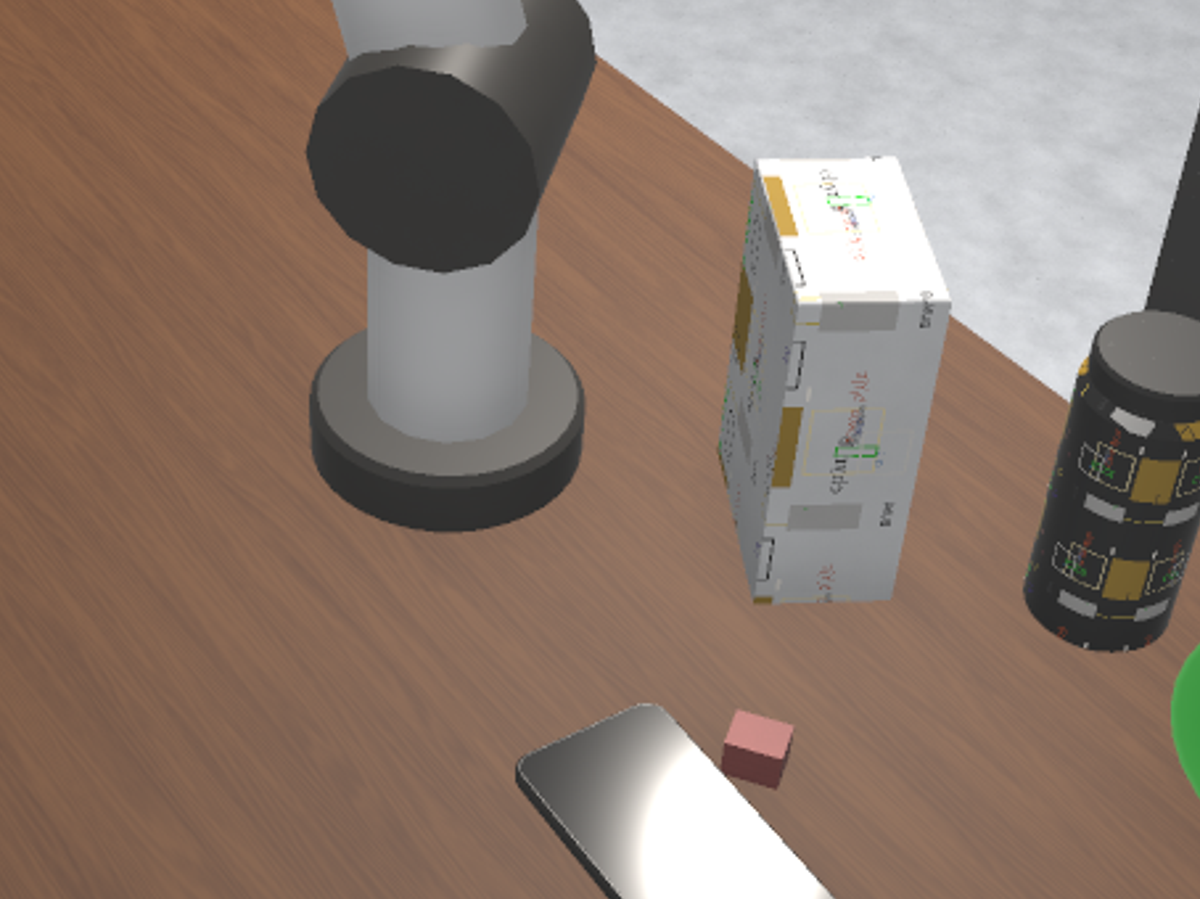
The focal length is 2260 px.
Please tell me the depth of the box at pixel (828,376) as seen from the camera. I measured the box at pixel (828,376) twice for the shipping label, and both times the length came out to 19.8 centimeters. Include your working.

Physical span ≈ 19.8 cm (from the question)
Endpoints: (805, 602), (862, 159)
Span in the image = √((862 − 805)² + (602 − 159)²) = 447 px
Depth = focal length × physical span ÷ span in the image = 2260 × 19.8 ÷ 447 = 100.1 cm
